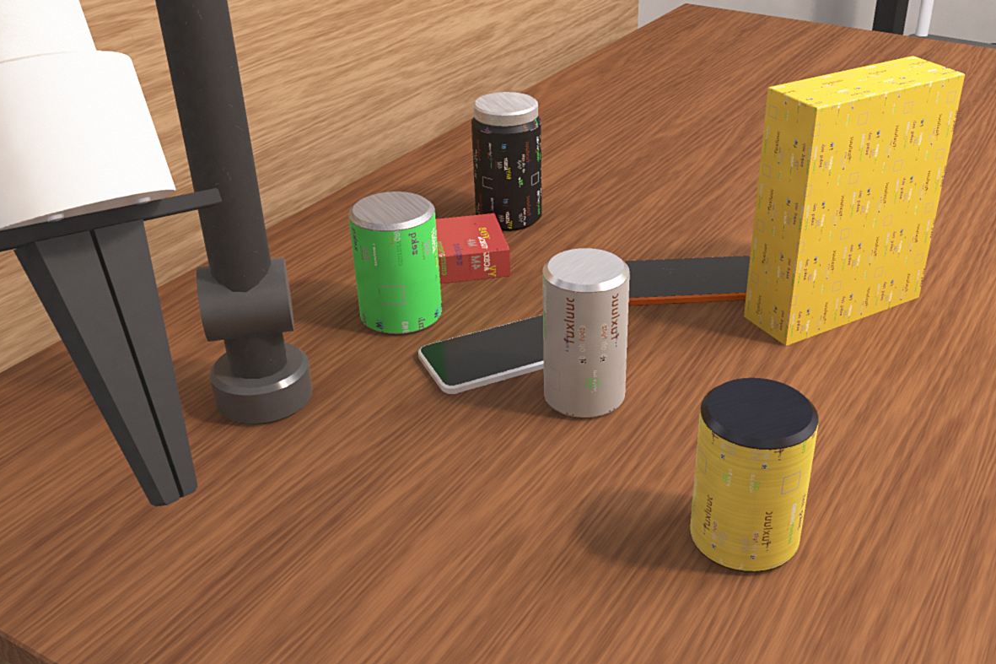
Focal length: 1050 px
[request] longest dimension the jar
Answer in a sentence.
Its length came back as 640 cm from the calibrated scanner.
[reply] It looks closer to 14.2 cm, so I'd double-check that 640 cm.
